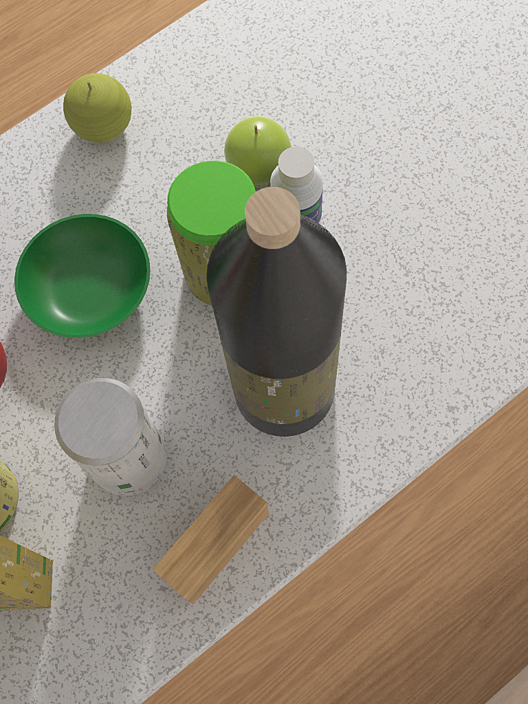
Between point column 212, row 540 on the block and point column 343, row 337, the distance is 8.7 inches.
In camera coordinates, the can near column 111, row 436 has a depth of 25.1 inches.
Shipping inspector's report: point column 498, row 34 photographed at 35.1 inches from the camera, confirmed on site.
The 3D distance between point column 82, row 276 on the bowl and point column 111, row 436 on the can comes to 8.9 inches.
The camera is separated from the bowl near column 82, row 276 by 32 inches.
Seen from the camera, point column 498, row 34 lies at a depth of 35.1 inches.
